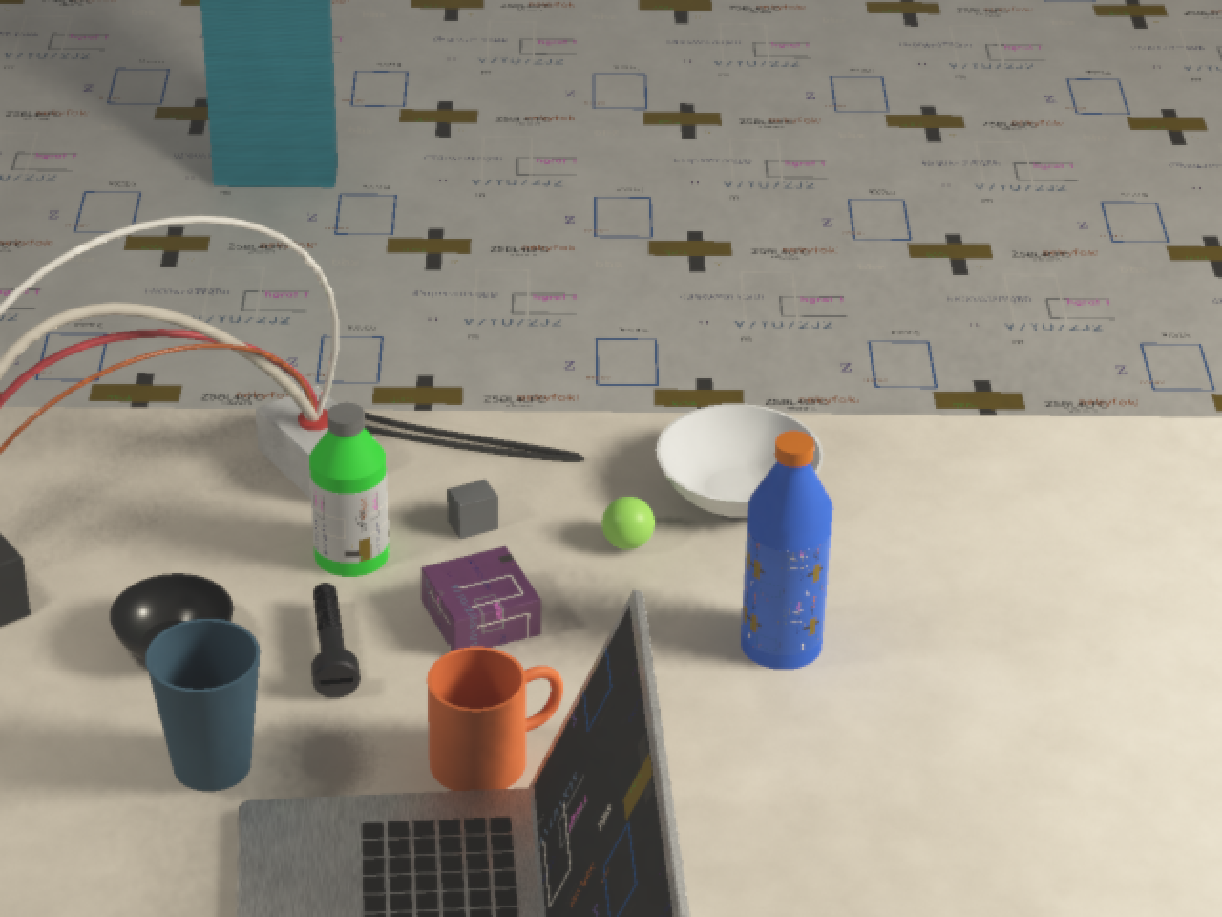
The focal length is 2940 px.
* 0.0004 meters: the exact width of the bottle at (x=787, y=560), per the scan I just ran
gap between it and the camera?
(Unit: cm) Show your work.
0.0004 meters can't be right, so I'll go by the picture.
Physical span: about 6.6 cm
Edges: (745, 548), (829, 553)
Span in pixels = sqrt((829 - 745)^2 + (553 - 548)^2) = 84 px
Distance = focal length * physical span / span in pixels = 2940 * 6.6 / 84 = 231.0 cm
